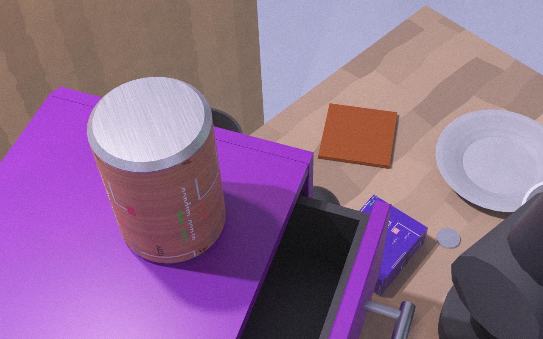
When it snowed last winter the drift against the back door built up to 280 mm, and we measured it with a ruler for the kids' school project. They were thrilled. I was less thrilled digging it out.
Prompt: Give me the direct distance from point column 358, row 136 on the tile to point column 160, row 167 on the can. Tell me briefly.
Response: About 467 mm.

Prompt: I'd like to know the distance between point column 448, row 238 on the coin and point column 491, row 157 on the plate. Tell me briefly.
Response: Straight line: 119 mm.

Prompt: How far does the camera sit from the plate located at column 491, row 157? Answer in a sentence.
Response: It's about 842 mm away.

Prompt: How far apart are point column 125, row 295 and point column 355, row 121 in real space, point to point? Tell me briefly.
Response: Somewhere around 446 mm.

